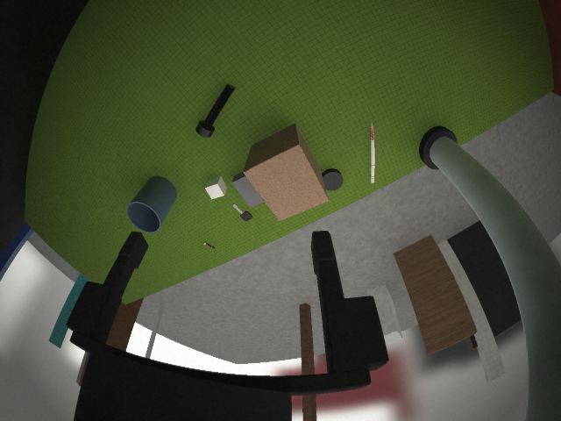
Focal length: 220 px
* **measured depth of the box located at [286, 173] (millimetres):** 300
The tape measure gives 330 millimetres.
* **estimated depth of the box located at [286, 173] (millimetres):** 330
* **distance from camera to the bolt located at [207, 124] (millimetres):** 359
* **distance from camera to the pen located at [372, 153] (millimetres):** 409
